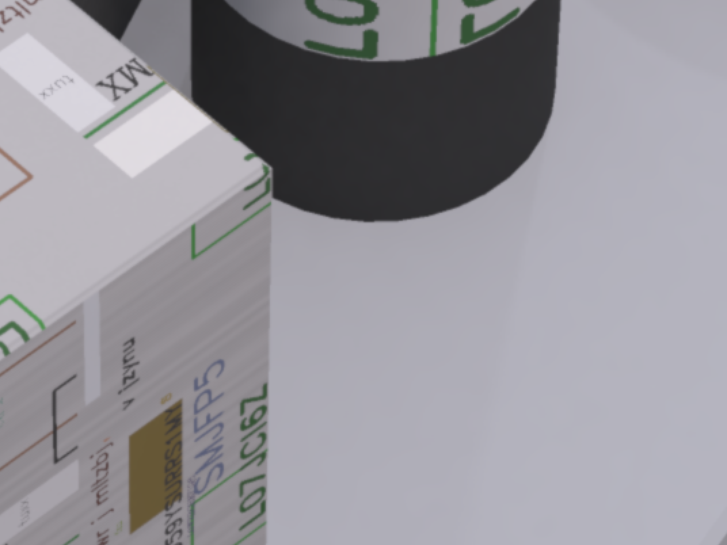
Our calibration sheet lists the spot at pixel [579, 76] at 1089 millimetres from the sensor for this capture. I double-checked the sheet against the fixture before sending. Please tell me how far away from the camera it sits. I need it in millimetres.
1089 millimetres from the camera.
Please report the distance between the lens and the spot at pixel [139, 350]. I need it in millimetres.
Depth: 836 millimetres.
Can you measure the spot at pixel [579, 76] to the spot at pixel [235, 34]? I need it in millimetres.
It comes to 62 millimetres.
